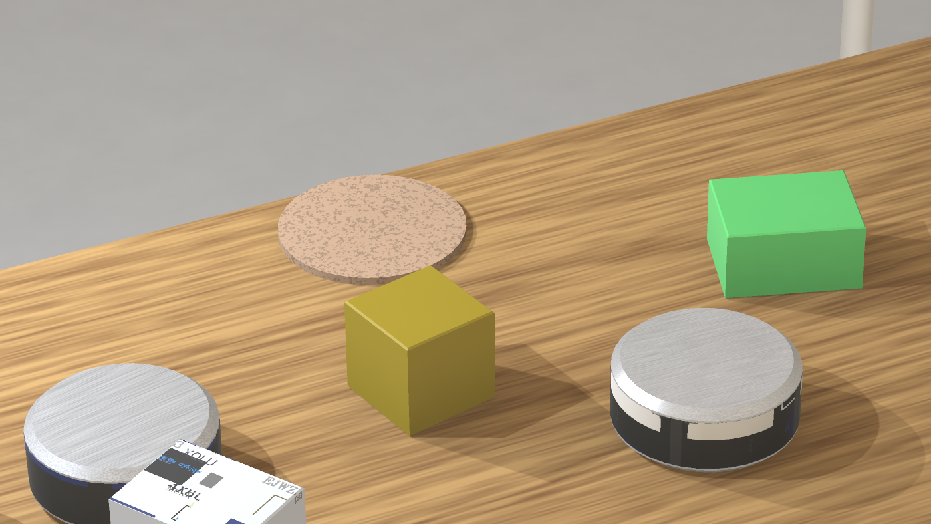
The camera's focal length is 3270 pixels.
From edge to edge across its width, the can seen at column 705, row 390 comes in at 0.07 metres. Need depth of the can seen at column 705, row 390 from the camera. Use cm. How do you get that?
True size = 7.0 cm (given)
Opposite edges: (610, 390), (801, 390)
Apparent size = 801 − 610 = 191 px
Depth = focal length × true size ÷ apparent size = 3270 × 7.0 ÷ 191 = 119.8 cm
